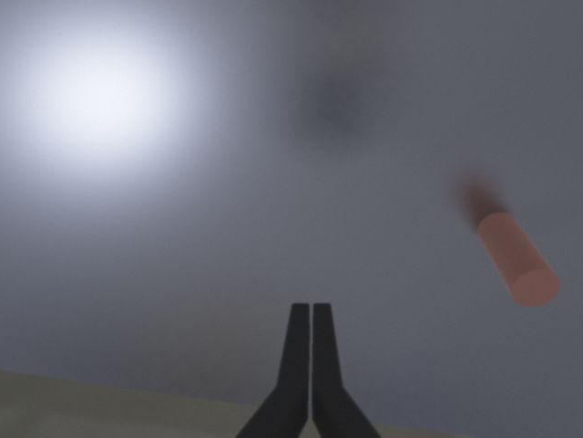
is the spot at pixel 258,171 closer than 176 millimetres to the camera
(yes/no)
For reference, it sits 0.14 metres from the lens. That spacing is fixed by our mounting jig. Yes
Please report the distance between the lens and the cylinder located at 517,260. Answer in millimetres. 118
